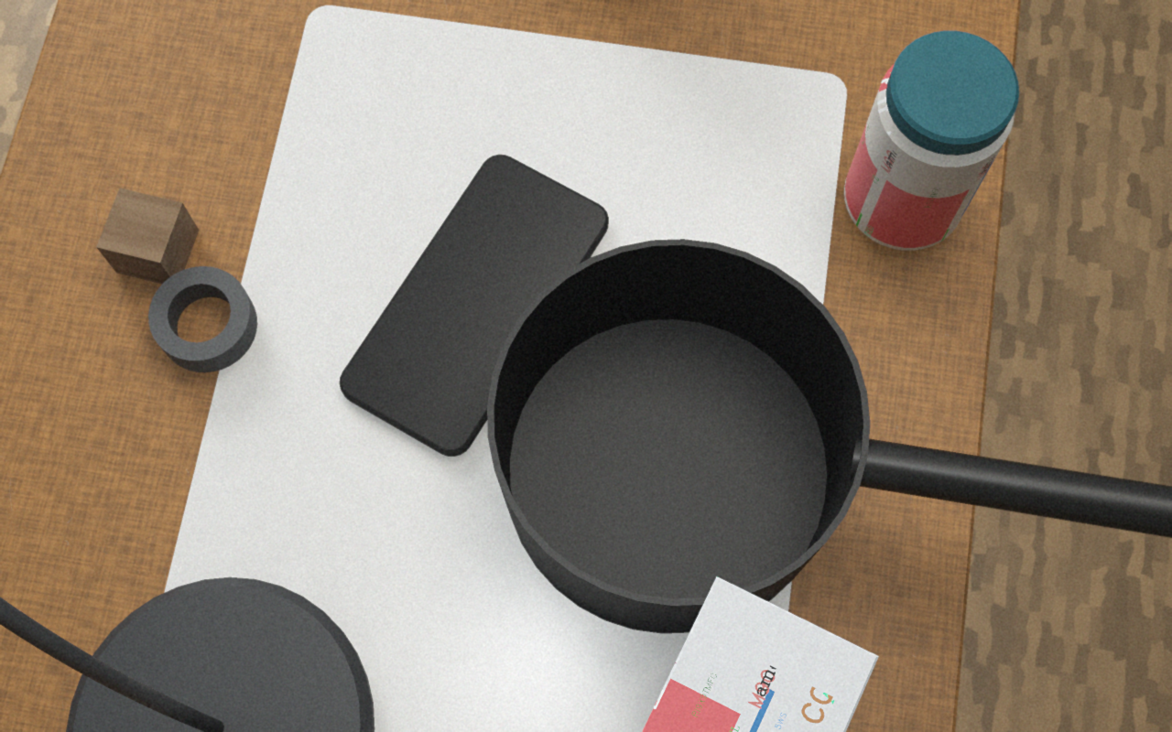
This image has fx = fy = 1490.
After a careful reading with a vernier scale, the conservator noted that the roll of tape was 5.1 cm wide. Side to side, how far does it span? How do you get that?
Physical span = 5.1 cm (from the question)
There's nothing to calculate: the width is 5.1 cm.
